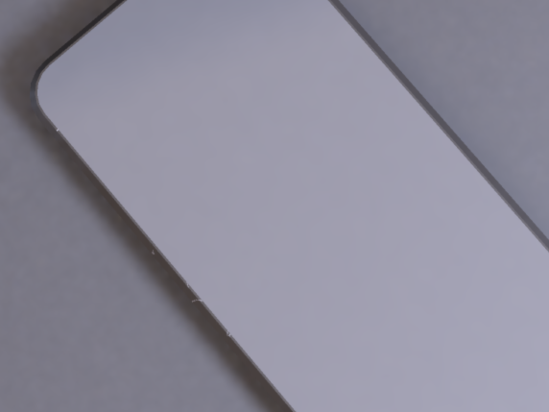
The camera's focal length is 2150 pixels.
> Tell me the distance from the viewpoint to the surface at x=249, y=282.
Approx. 47.1 centimetres.
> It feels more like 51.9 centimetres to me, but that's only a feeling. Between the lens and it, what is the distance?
Approx. 47.1 centimetres.
